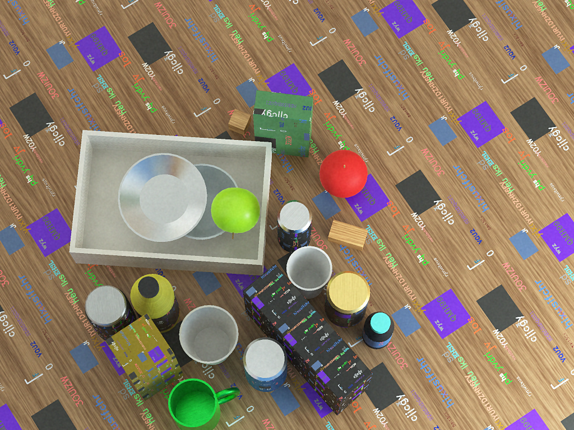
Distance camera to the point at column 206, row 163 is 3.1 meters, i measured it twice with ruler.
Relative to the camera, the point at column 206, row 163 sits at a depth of 3.1 meters.
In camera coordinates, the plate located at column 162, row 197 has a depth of 3.01 meters.
